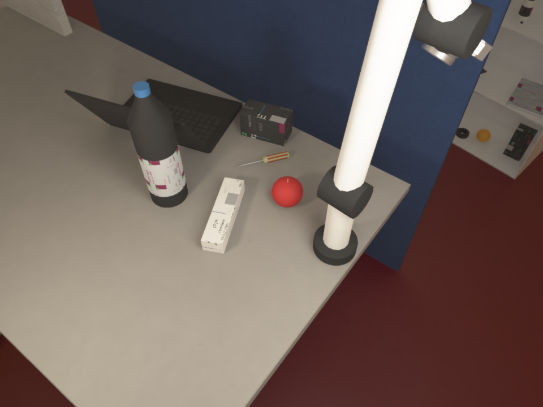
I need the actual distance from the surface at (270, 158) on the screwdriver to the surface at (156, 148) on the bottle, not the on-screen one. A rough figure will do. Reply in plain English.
Straight-line distance, the surface at (270, 158) on the screwdriver to the surface at (156, 148) on the bottle: 32 centimetres.
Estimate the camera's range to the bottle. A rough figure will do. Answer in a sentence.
The camera is separated from the bottle by 93 centimetres.
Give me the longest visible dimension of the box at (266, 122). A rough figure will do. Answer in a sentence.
The longest visible dimension of the box at (266, 122) is 14 centimetres.
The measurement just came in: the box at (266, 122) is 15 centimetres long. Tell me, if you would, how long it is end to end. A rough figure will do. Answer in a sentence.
The longest visible dimension of the box at (266, 122) is 15 centimetres.
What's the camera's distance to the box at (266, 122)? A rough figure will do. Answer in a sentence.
The box at (266, 122) is at a depth of 126 centimetres.
